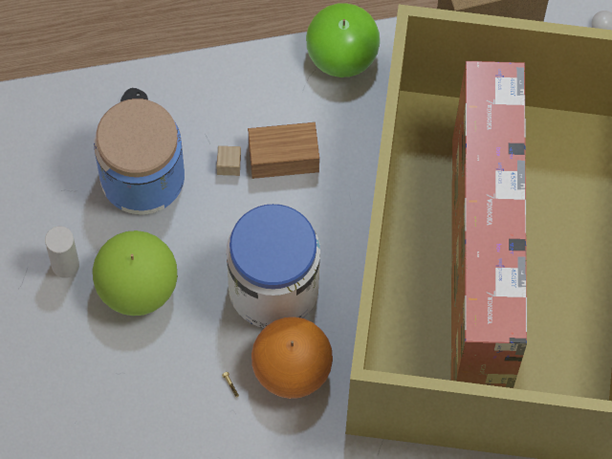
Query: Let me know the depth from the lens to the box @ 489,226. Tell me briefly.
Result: It's about 2.07 meters away.
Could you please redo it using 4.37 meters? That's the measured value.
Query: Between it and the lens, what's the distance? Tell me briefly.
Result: The answer is 4.37 meters.
